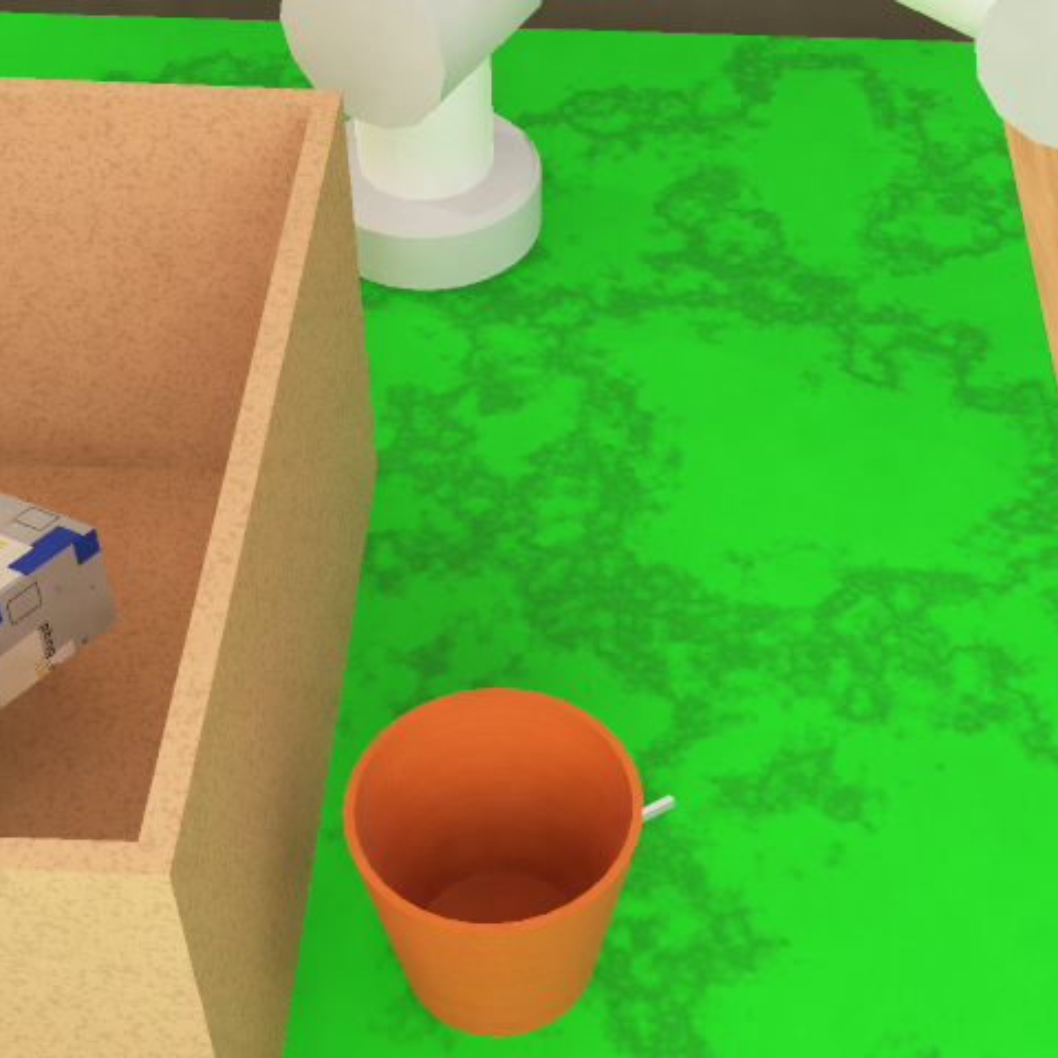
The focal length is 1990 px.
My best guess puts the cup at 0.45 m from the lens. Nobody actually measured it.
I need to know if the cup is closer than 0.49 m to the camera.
nope
